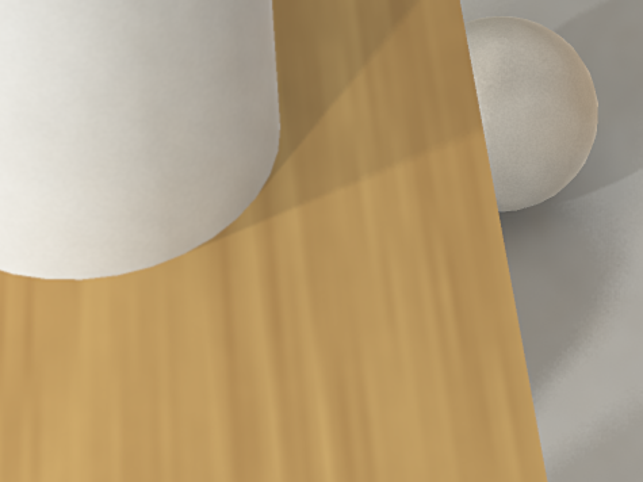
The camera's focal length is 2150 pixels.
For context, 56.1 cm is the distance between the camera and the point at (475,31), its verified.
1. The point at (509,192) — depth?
56 cm.
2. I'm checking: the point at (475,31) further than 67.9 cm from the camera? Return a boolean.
False
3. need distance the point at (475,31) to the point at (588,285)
7.3 cm.
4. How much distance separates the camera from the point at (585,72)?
56.4 cm.
